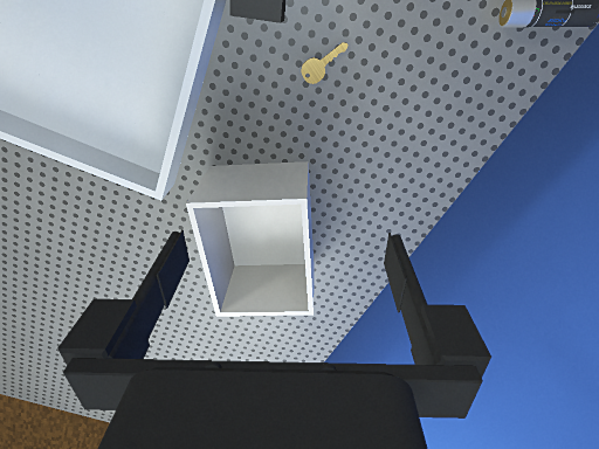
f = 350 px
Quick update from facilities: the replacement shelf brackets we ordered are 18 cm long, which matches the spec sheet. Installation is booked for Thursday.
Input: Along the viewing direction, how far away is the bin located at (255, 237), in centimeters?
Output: 41 cm
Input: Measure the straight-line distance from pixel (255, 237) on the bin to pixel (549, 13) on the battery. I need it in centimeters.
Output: 34 cm
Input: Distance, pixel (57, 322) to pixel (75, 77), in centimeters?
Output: 37 cm
